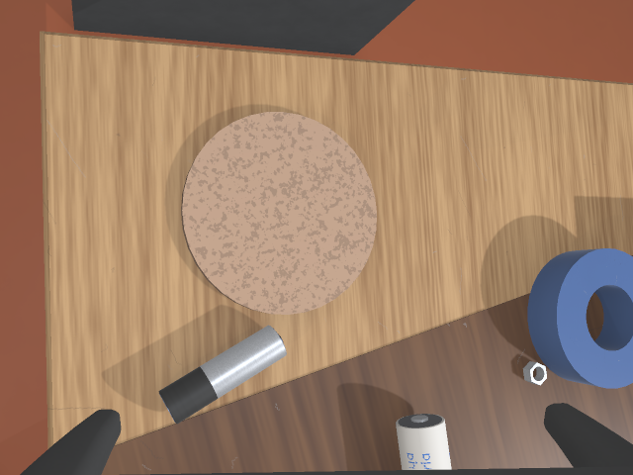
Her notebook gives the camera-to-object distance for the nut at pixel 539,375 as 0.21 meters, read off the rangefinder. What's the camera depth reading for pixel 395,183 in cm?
19.7 centimeters
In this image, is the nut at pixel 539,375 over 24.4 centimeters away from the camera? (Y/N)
N
